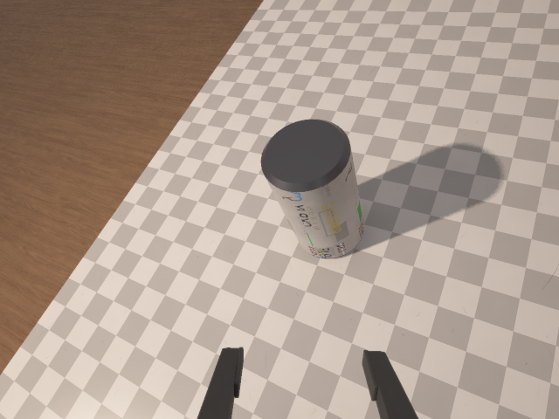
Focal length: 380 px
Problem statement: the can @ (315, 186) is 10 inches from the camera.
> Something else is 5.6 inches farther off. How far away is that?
15.6 inches
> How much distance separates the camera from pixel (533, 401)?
about 10.2 inches
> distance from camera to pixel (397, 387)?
about 4.8 inches
